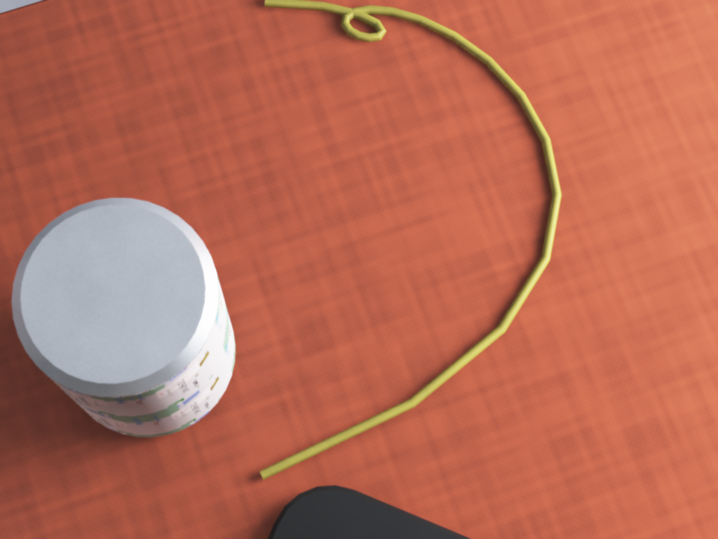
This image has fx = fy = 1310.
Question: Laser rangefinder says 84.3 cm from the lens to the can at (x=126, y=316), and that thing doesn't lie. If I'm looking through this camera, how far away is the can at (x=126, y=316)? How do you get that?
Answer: Distance from the camera: about 84.3 cm (given)
There's nothing to calculate: the depth is 84.3 cm.
